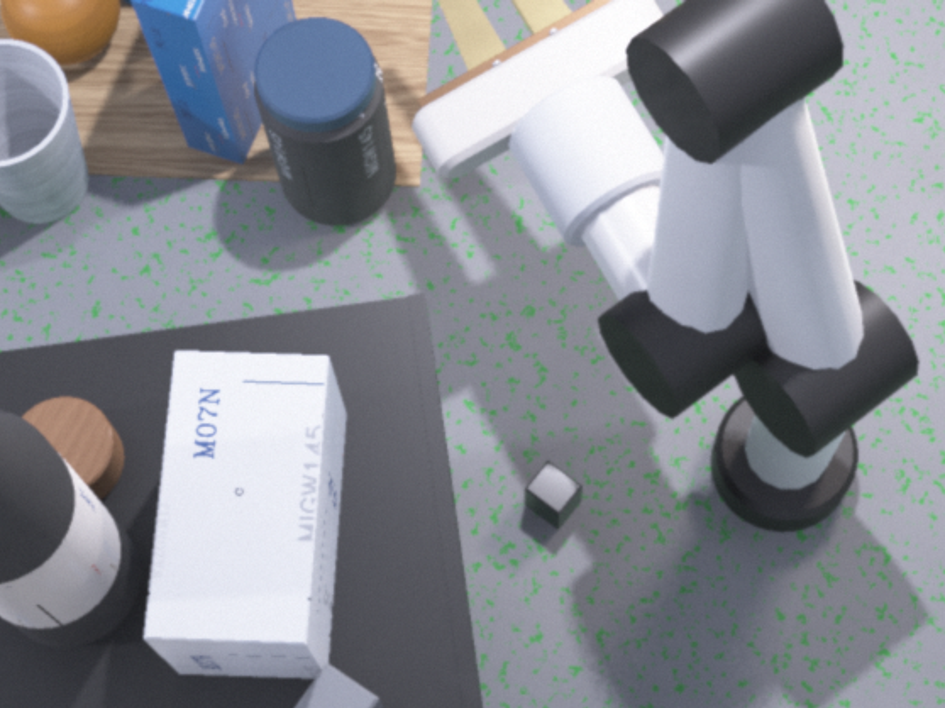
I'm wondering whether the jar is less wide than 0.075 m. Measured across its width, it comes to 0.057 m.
yes
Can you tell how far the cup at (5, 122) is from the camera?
0.896 m
